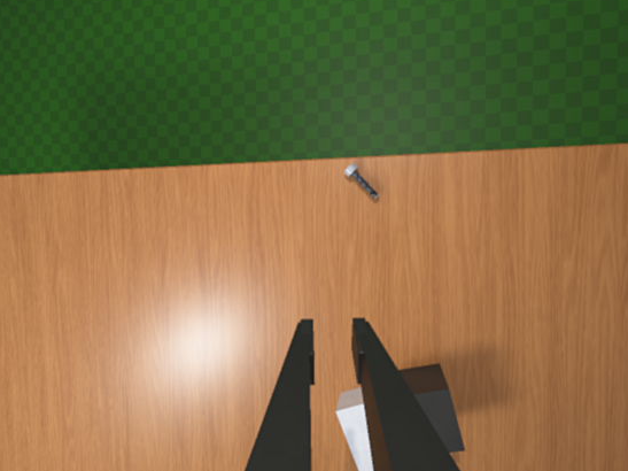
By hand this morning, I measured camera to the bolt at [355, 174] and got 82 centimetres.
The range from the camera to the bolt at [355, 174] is 82 centimetres.
